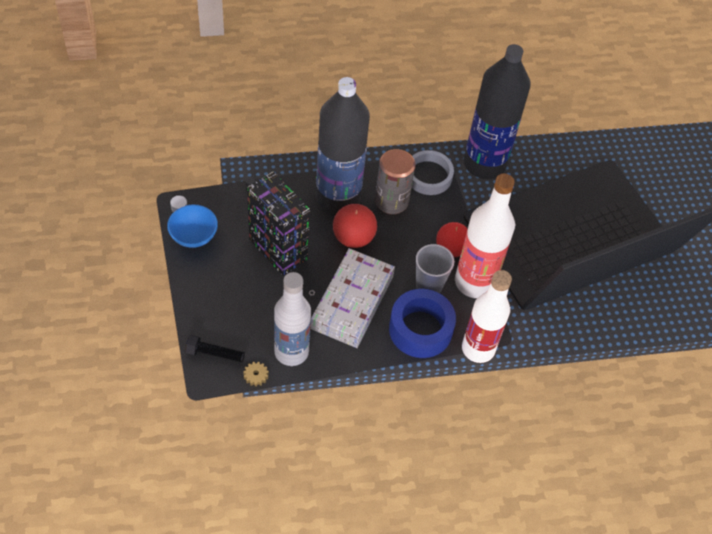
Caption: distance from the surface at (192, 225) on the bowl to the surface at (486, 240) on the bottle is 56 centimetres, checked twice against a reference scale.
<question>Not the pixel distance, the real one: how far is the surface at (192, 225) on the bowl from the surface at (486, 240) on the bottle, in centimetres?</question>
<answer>56</answer>
